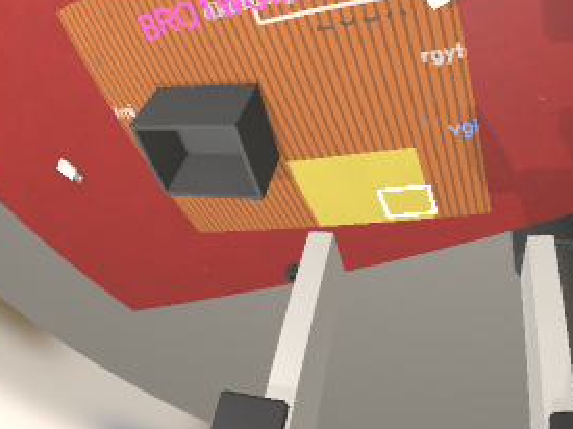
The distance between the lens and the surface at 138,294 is 821 millimetres.
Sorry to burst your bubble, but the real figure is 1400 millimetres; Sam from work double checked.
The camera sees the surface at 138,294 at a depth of 1400 millimetres.
